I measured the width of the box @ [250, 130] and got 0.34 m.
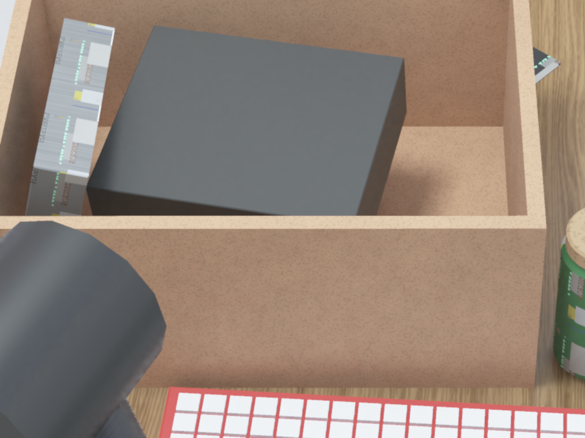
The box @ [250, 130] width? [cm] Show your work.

Physical size = 34.0 cm (your figure)
No estimate is needed, so the answer is 34.0 cm.
